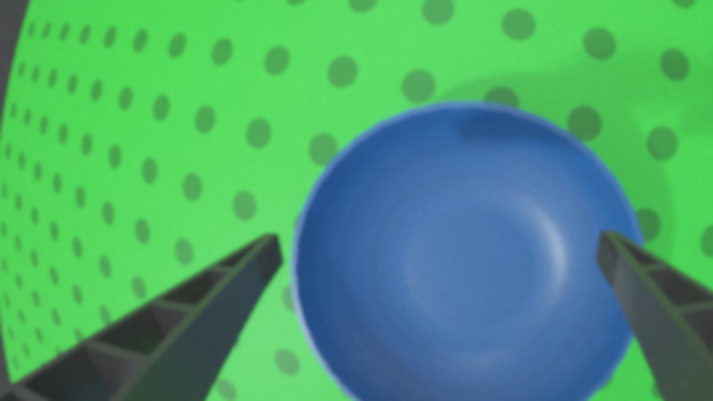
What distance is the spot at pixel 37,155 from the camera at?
0.367 m.

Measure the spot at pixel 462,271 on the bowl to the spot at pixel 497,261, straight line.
0.019 m.

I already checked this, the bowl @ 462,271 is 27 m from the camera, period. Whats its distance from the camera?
It looks closer to 0.223 m, so I'd double-check that 27 m.

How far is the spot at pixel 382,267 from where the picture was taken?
0.237 m.

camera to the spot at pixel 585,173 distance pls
0.172 m.

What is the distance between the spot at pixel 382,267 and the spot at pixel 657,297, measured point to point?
0.17 m.

